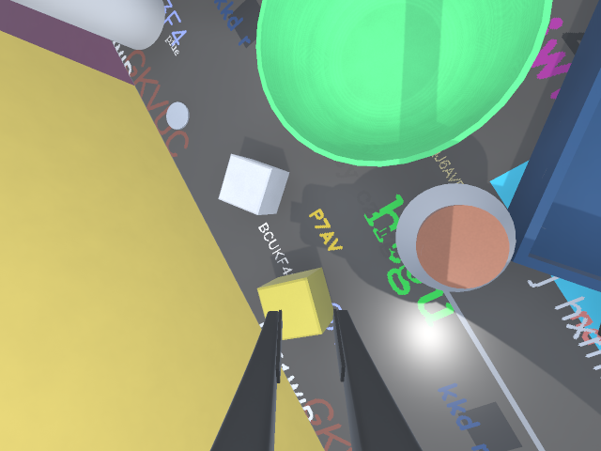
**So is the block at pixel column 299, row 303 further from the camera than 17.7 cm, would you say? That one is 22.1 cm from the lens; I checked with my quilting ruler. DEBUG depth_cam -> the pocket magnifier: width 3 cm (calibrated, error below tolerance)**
yes

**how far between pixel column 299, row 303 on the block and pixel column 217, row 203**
~12 cm

